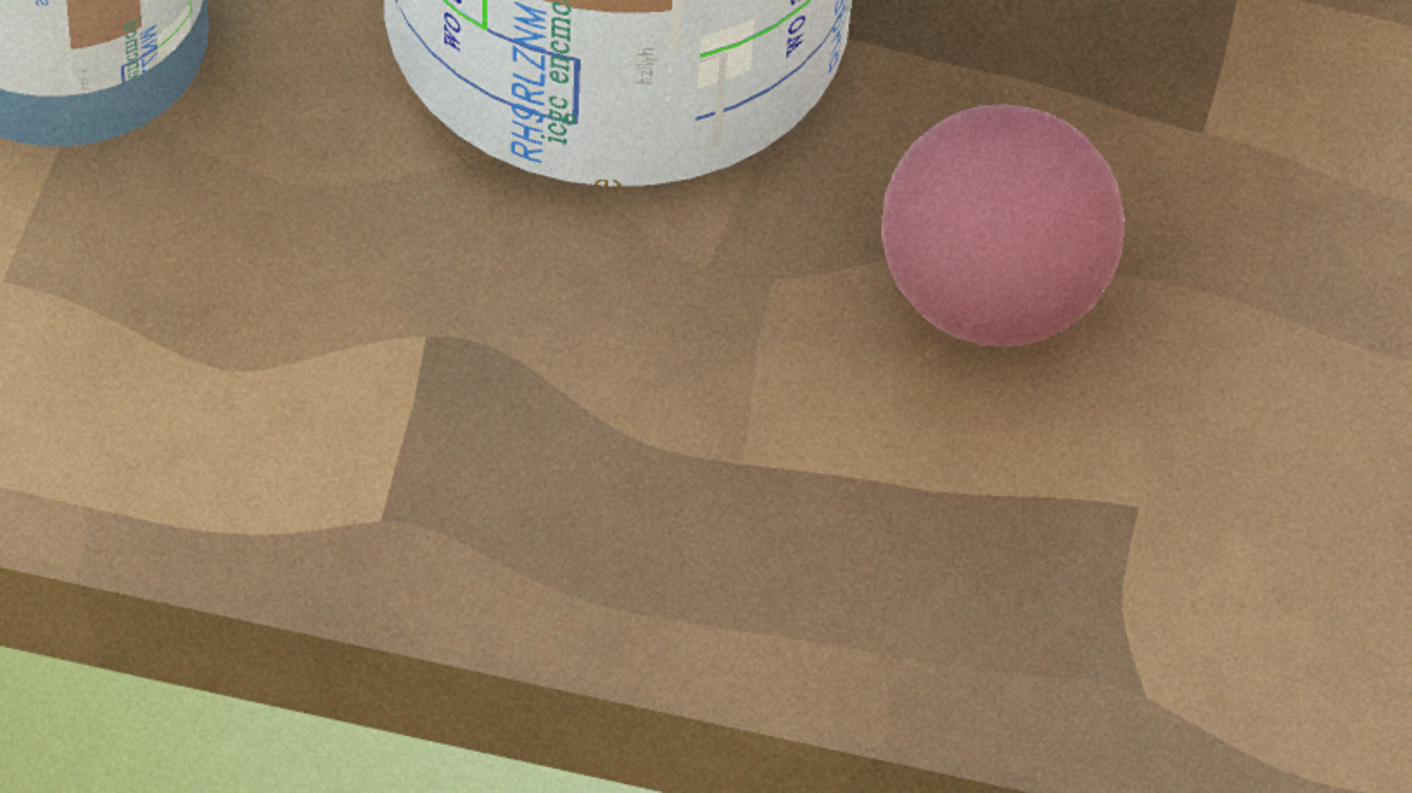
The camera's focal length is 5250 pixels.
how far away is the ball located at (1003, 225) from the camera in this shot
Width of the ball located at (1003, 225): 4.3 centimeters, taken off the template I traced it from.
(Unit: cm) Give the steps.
Real size = 4.3 cm (as stated)
Opposite edges: (911, 301), (1095, 148)
Size in pixels = sqrt((1095 - 911)**2 + (301 - 148)**2) = 239 px
Depth = focal length * real size / size in pixels = 5250 * 4.3 / 239 = 94.5 cm
